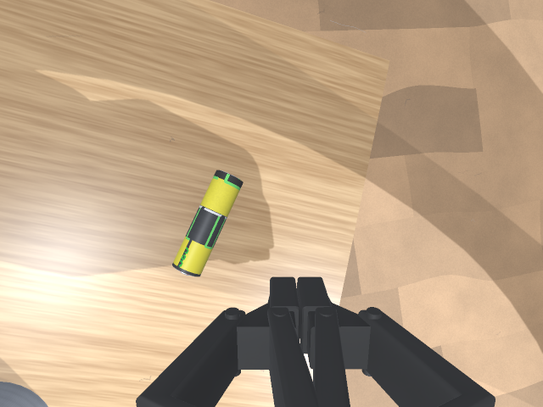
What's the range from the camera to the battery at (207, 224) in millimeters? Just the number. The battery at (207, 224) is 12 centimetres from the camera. 120
